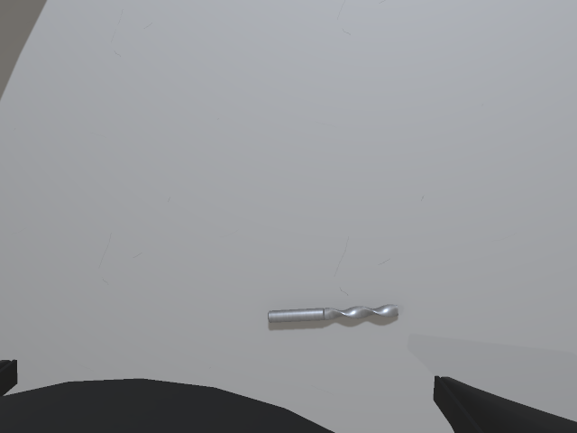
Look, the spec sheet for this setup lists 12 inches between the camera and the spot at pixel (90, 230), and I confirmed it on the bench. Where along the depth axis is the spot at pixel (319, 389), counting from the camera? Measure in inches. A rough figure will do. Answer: 11
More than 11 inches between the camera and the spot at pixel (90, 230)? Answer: Yes.
